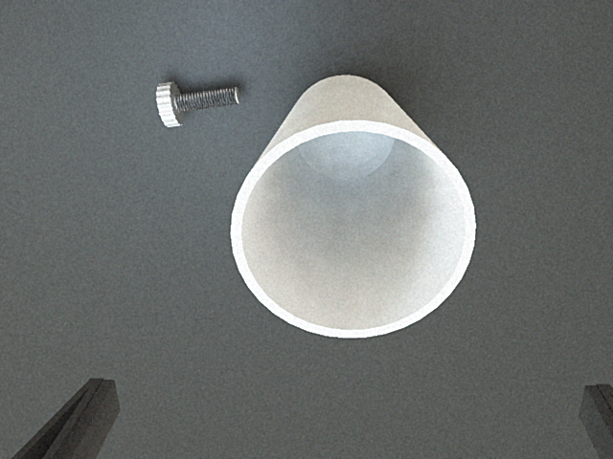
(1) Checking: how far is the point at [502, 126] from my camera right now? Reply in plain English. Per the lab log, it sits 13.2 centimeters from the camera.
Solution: It's 13.2 centimeters away.
